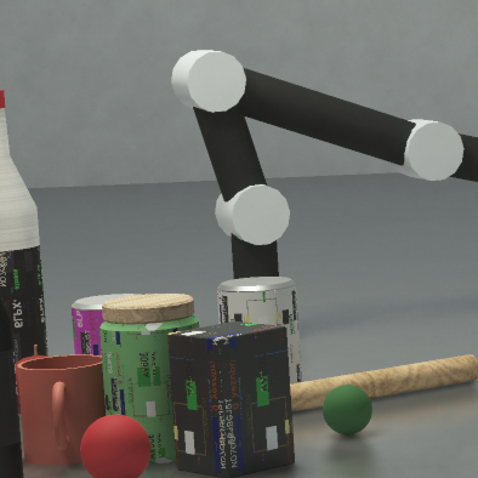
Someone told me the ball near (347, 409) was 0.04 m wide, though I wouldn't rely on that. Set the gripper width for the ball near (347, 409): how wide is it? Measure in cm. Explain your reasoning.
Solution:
Distance from the camera ≈ 217.0 cm
Endpoints: (323, 409), (371, 409)
Apparent size = 371 − 323 = 48 px
Focal length ≈ 2550 px
True size = distance from the camera × apparent size ÷ focal length = 217.0 × 48 ÷ 2550 = 4.1 cm
